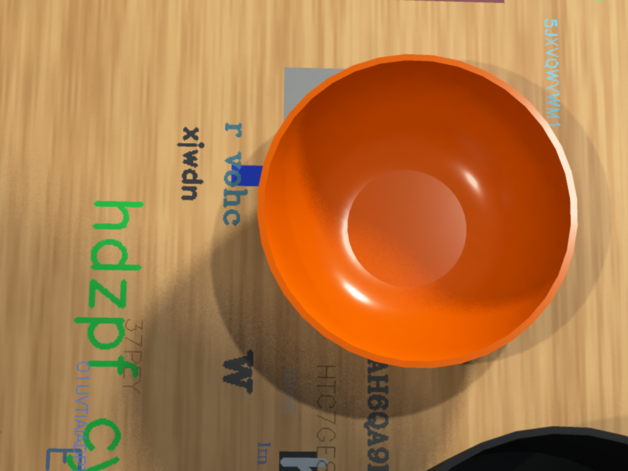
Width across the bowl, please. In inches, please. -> 6 inches
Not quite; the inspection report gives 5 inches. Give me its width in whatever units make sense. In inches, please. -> 5 inches
